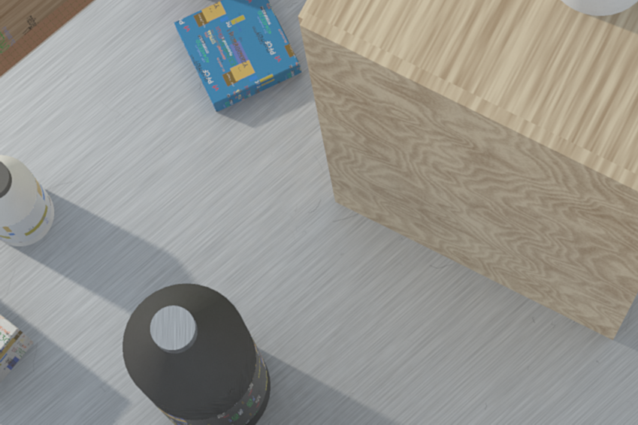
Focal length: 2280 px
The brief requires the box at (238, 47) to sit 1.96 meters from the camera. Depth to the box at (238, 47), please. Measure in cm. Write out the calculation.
Physical size ≈ 7.7 cm
Endpoints: (195, 67), (280, 27)
Size in pixels = √((280 − 195)² + (67 − 27)²) = 94 px
Distance from the camera = focal length × physical size / size in pixels = 2280 × 7.7 / 94 = 186.8 cm
